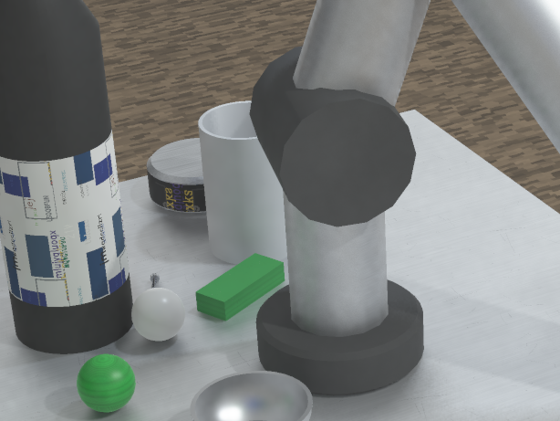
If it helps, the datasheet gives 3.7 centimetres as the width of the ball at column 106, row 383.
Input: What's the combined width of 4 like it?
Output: 14.8 centimetres
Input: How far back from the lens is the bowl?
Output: 109.9 centimetres
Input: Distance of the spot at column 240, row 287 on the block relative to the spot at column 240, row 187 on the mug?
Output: 7.8 centimetres
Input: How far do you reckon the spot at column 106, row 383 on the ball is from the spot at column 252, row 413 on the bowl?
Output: 9.5 centimetres
